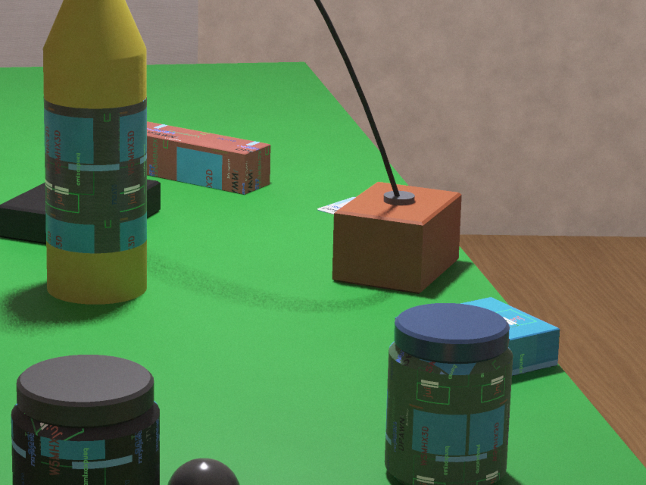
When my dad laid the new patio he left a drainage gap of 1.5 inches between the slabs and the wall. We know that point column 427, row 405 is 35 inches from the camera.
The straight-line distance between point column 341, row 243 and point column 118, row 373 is 14 inches.
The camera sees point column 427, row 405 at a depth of 35 inches.
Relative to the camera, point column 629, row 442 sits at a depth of 101 inches.
